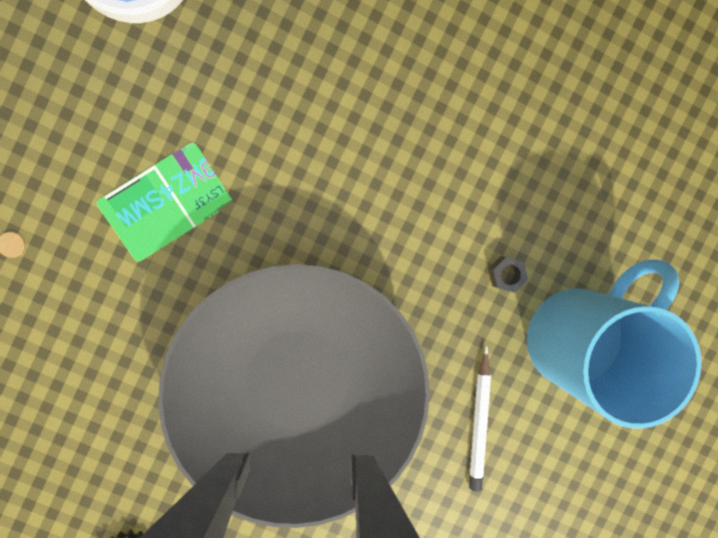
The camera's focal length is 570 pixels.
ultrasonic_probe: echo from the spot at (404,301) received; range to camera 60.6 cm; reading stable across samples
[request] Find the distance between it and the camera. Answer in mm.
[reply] 606
